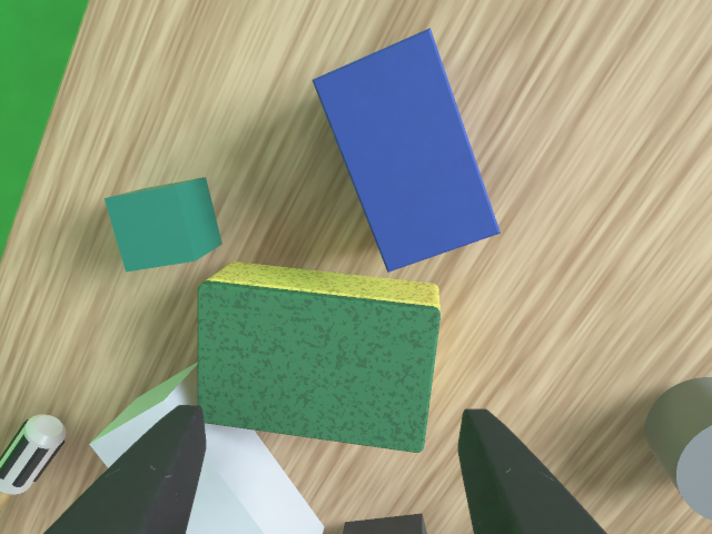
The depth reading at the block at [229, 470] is 9.2 inches.
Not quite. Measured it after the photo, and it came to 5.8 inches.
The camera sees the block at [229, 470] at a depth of 5.8 inches.
